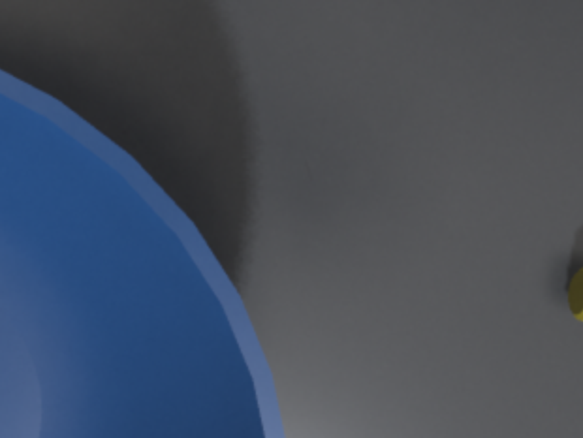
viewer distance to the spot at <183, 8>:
17.1 centimetres
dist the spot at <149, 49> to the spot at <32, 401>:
7.3 centimetres
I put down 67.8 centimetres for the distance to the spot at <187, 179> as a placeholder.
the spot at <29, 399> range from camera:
17.9 centimetres
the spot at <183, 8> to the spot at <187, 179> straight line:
3.2 centimetres
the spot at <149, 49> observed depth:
17.2 centimetres
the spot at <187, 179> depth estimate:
17.7 centimetres
